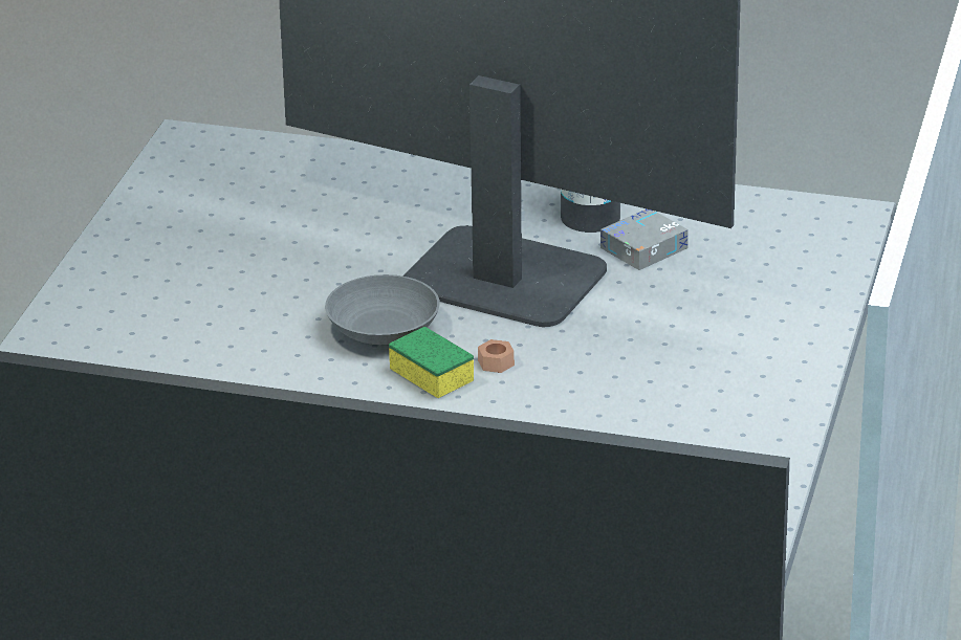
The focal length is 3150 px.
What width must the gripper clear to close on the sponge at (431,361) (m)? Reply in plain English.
I'd put it at 0.07 m.
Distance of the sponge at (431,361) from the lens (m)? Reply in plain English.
Around 3.68 m.
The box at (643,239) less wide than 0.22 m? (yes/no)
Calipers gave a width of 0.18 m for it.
yes
